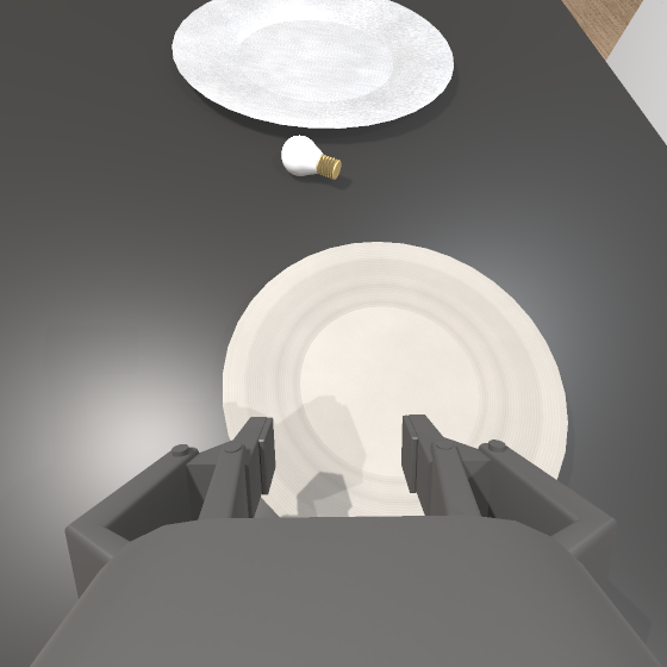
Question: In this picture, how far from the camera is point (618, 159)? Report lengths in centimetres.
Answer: 31.9 centimetres

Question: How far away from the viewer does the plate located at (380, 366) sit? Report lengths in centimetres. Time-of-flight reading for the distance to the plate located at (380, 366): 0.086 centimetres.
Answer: 0.086 centimetres can't be right. It looks like about 20.7 centimetres.

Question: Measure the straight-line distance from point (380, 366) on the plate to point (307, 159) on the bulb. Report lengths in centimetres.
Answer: 15.8 centimetres

